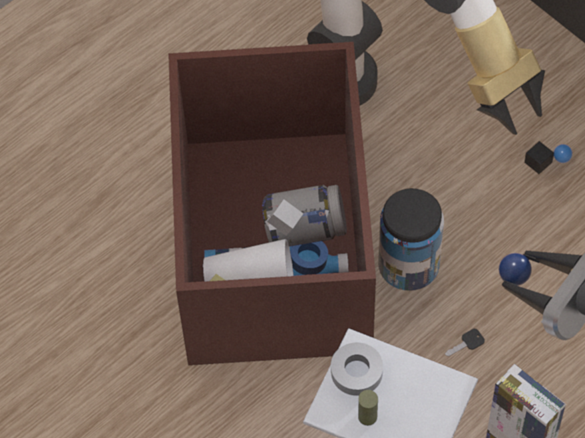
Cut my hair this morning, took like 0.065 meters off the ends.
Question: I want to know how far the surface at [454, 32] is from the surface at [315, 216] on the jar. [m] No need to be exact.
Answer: 0.5 meters.

